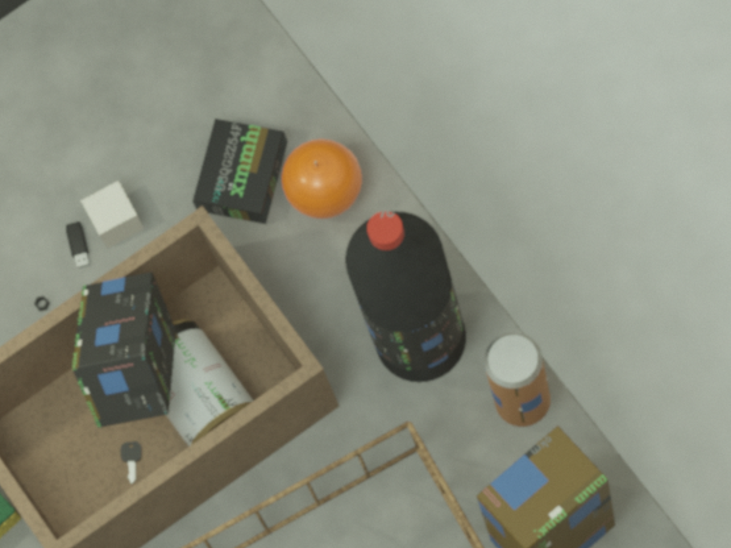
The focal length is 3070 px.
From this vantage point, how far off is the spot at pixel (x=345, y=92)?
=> Approximately 12.2ft.
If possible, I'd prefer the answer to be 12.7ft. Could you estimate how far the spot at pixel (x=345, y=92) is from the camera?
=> Approximately 12.2ft.
